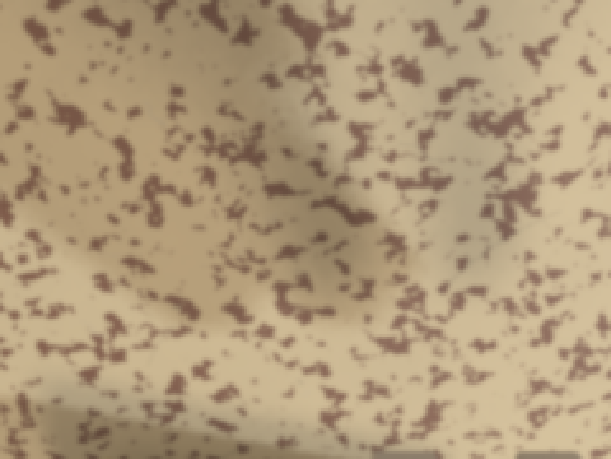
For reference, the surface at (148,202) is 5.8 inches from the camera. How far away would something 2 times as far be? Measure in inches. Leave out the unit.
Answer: 11.6
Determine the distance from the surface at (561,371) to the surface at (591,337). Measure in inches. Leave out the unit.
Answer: 0.3
